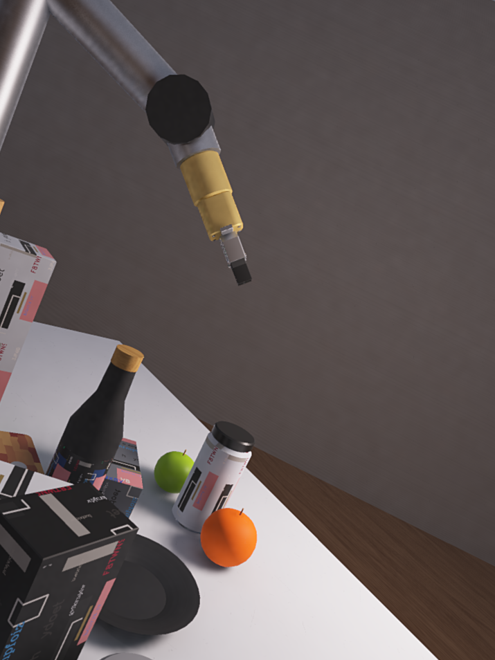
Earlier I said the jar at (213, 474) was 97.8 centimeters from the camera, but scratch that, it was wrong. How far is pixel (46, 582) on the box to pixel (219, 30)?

296.4 centimeters

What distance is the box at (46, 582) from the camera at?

36.5 centimeters

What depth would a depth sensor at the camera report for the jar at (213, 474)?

73.7 centimeters

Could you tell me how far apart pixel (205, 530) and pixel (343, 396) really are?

233.1 centimeters

